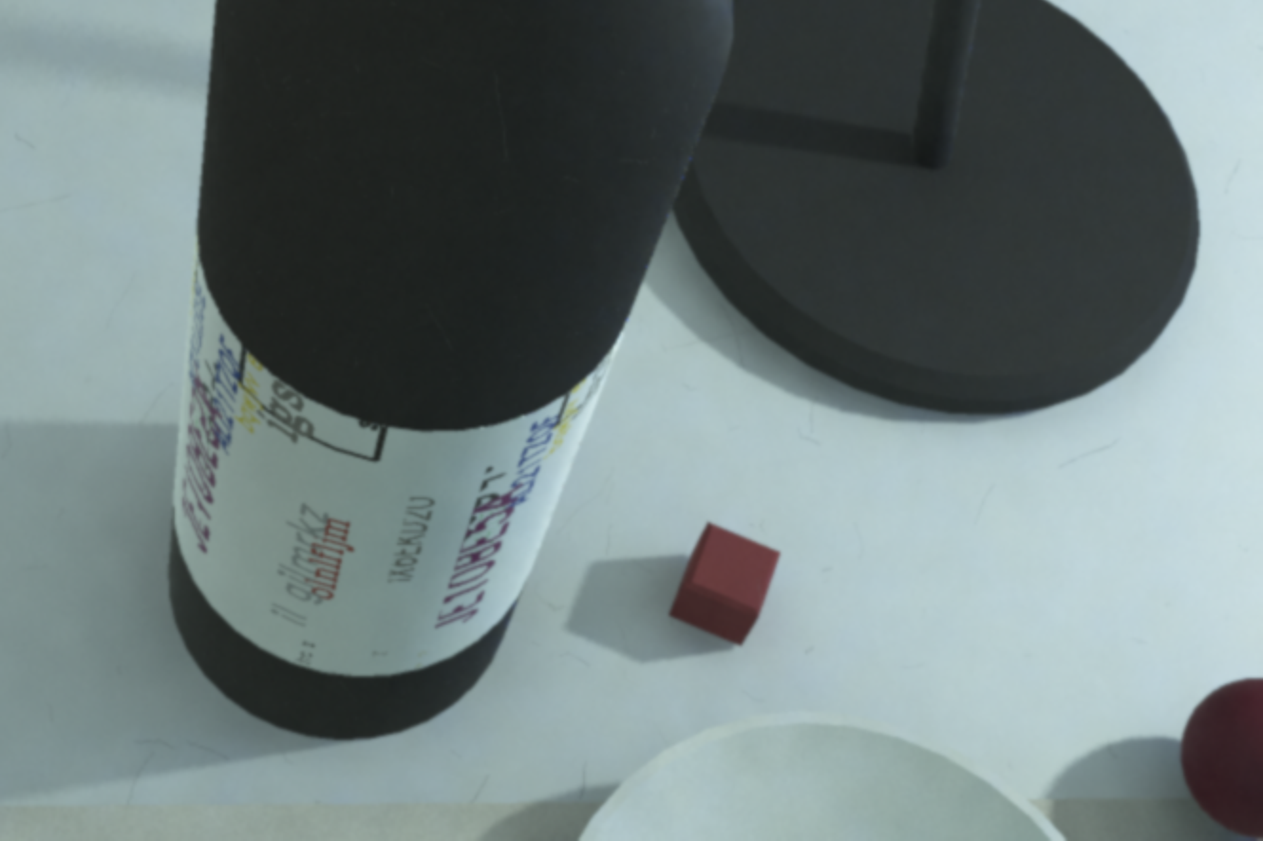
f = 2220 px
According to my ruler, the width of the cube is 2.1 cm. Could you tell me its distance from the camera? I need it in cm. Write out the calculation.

True size ≈ 2.1 cm (from the question)
Endpoints: (687, 568), (764, 600)
Size in the image = √((764 - 687)² + (600 - 568)²) = 83 px
Distance from the camera = focal length · true size / size in the image = 2220 · 2.1 / 83 = 56.2 cm
